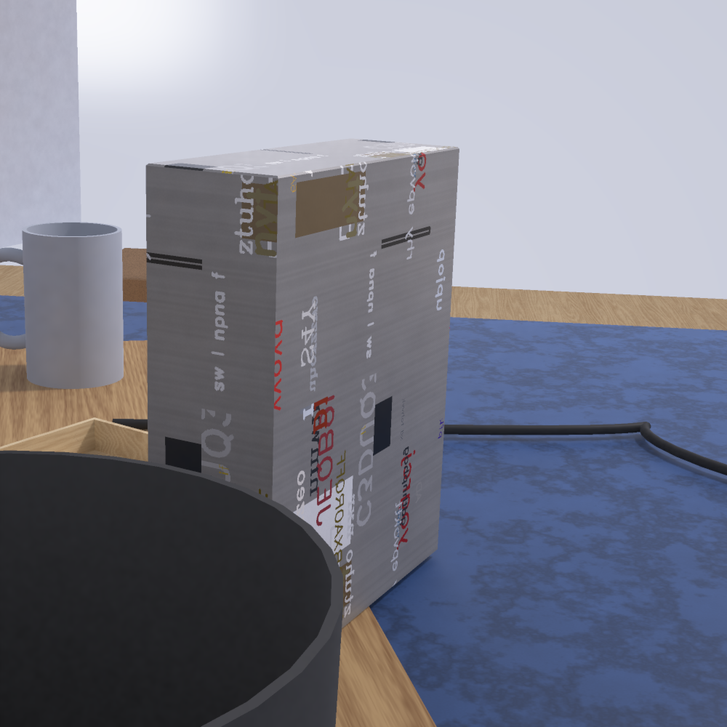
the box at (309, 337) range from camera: 483 millimetres
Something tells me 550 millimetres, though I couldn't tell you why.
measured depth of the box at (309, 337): 483 millimetres
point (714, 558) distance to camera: 646 millimetres
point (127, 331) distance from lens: 1073 millimetres
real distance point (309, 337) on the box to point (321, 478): 62 millimetres
